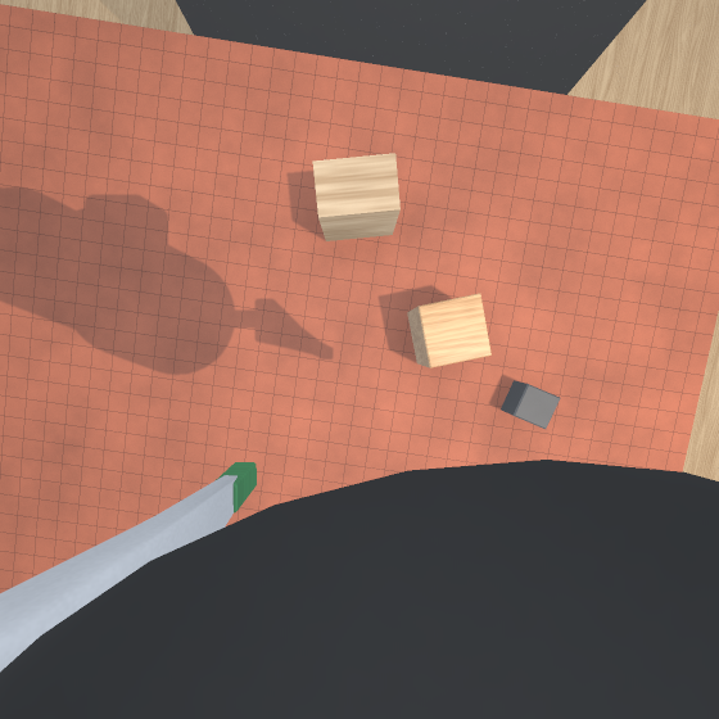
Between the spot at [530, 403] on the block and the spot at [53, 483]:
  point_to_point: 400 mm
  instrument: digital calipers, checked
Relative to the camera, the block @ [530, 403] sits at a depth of 211 mm.
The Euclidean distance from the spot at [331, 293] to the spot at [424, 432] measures 140 mm.
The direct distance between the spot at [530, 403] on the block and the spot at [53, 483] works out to 400 mm.
